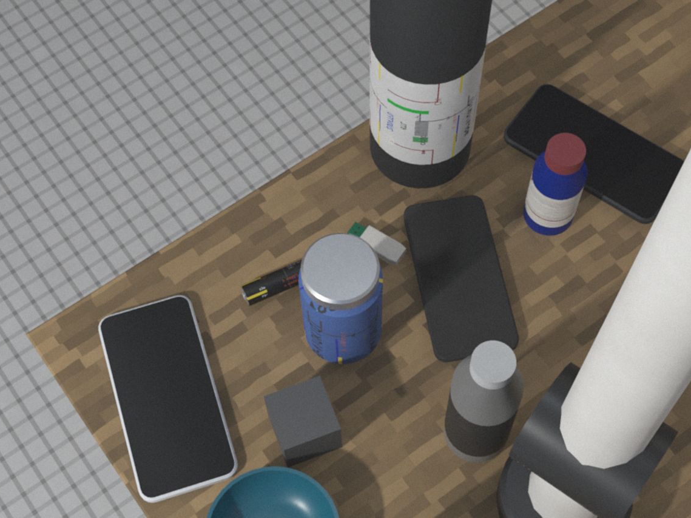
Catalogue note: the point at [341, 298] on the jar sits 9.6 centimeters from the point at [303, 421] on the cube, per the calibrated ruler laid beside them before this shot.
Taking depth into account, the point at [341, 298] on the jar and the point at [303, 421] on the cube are 9.6 centimeters apart.
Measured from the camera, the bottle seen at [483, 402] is 75.3 centimeters away.
